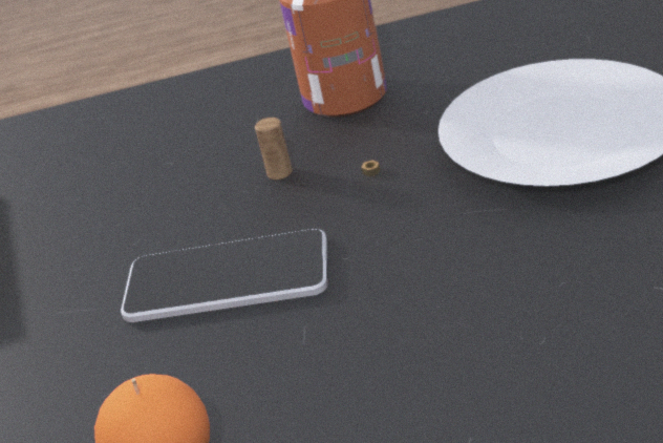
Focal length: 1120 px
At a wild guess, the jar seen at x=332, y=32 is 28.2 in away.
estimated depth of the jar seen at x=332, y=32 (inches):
37.3
